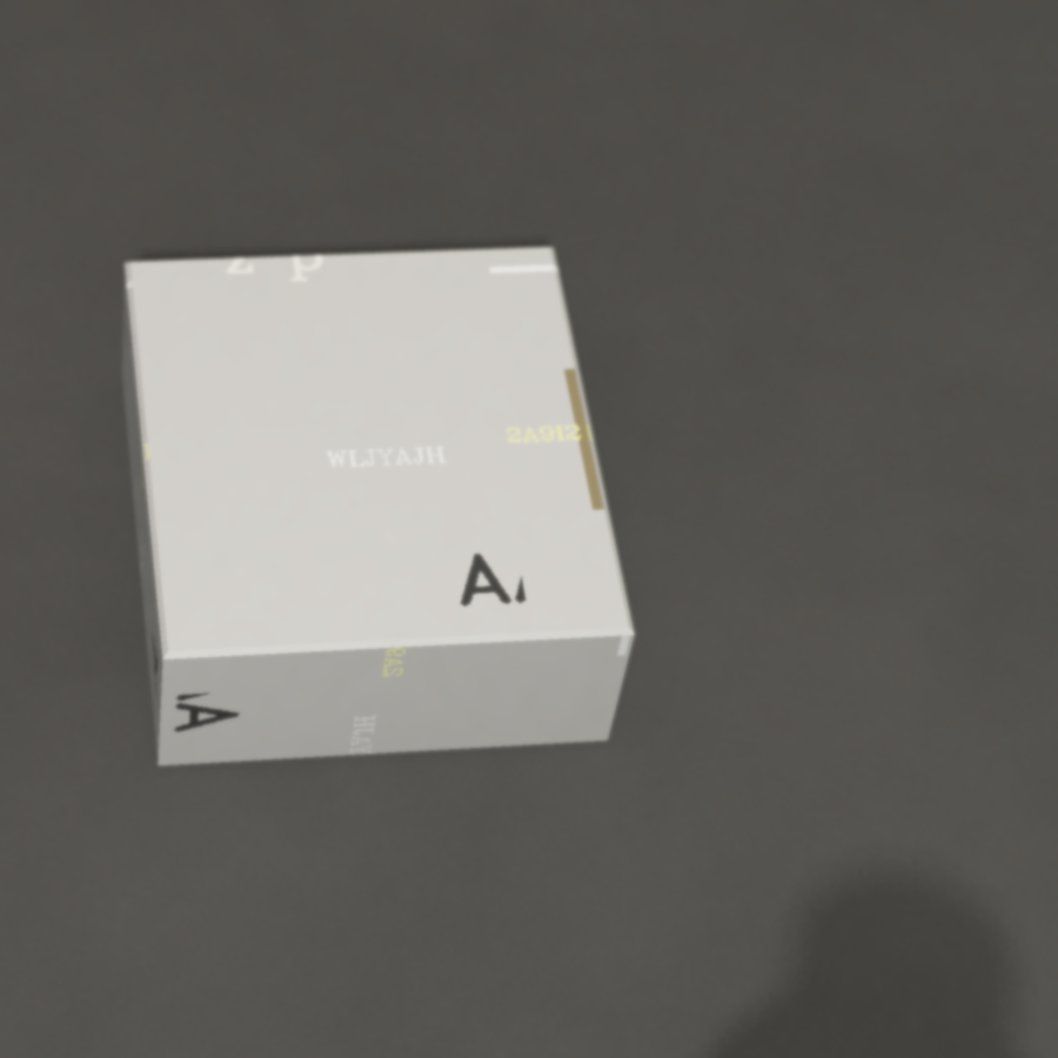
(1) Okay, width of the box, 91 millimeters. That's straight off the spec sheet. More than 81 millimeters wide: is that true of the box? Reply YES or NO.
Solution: YES
